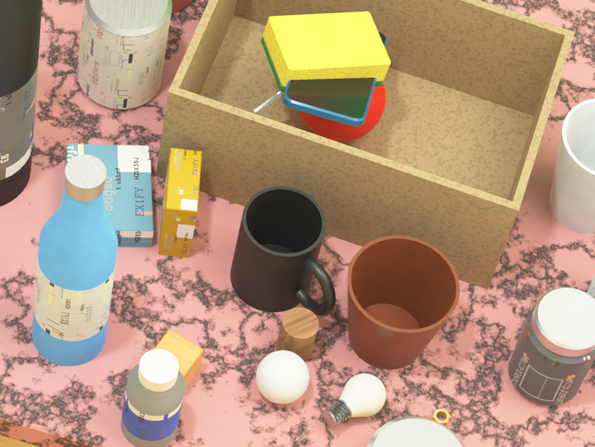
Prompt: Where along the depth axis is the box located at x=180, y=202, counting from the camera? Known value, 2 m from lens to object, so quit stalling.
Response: 2 m

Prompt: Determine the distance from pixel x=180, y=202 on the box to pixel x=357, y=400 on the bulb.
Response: Approximately 0.24 m

